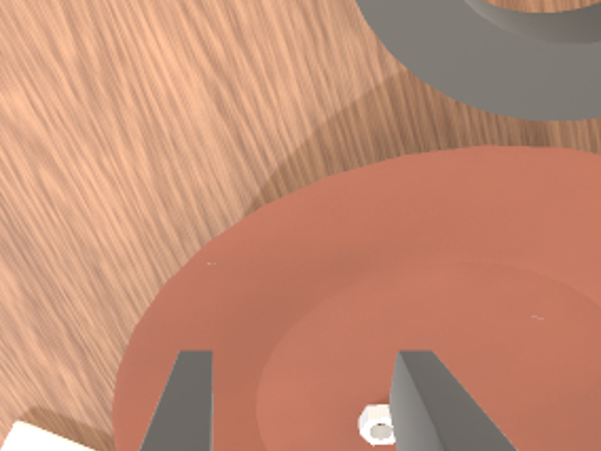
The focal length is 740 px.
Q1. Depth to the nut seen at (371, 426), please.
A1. 0.262 metres

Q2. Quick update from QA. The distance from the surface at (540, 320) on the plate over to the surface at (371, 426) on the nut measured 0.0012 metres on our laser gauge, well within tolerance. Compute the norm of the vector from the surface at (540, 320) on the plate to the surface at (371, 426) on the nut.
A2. That 0.0012 metres doesn't fit this picture. I'd estimate 0.067 metres.

